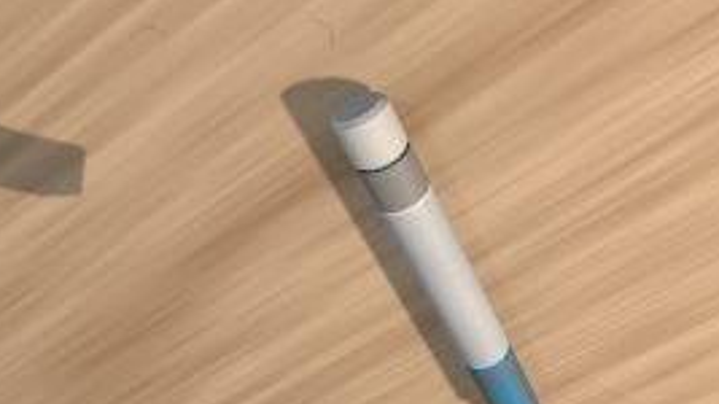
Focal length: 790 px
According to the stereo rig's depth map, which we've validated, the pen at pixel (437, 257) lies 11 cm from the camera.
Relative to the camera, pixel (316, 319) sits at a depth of 13 cm.
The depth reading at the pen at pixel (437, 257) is 11 cm.
